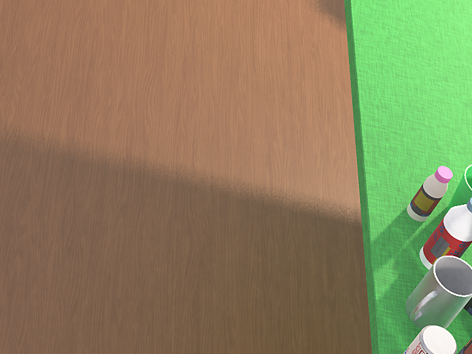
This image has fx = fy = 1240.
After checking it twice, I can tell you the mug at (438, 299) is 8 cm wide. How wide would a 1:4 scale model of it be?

2 cm.

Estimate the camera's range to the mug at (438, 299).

200 cm.

